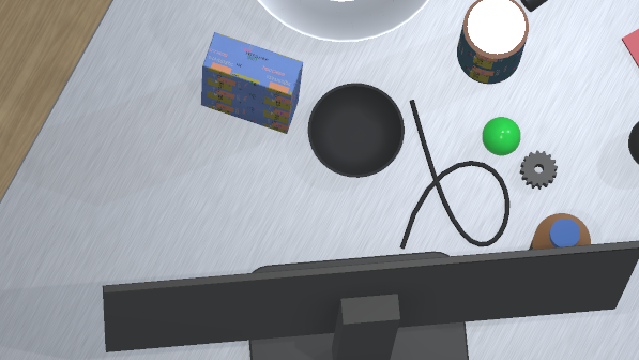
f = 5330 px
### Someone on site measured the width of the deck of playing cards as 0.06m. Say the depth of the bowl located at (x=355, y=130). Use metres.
5.44

